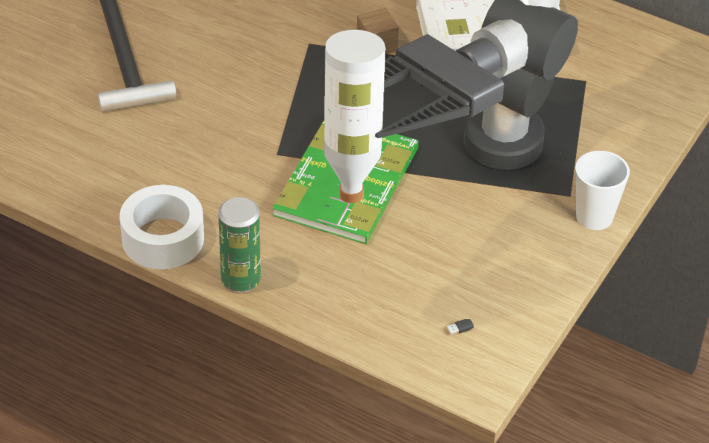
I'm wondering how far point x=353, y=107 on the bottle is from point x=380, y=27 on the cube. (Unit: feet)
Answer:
2.1
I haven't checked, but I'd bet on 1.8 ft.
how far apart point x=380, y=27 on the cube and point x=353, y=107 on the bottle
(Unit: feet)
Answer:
2.1
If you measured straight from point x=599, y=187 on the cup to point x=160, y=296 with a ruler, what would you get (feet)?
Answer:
4.4
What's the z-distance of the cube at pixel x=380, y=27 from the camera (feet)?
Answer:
9.3
